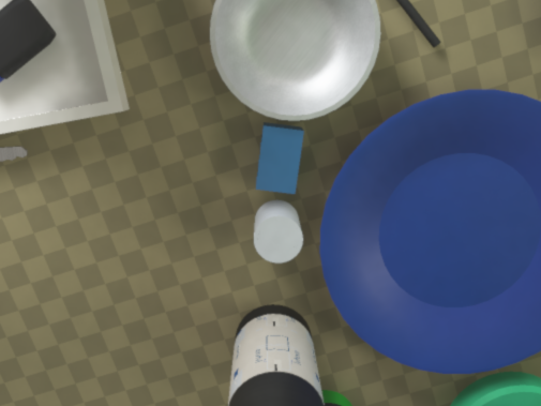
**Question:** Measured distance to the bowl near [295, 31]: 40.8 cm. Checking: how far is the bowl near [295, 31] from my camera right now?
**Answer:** 40.8 cm.

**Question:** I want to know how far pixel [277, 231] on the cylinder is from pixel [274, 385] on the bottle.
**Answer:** 10.7 cm.

